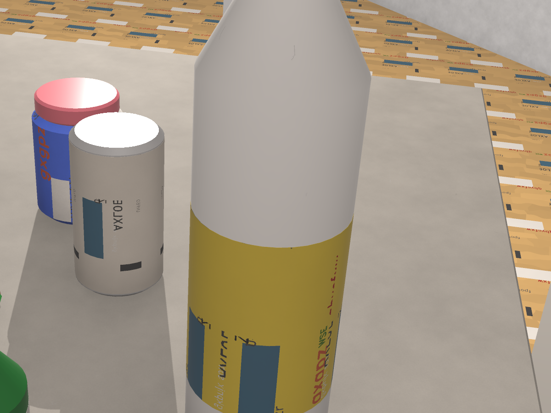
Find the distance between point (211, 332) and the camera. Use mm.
493
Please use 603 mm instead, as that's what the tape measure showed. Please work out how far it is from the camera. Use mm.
603
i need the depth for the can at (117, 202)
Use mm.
766
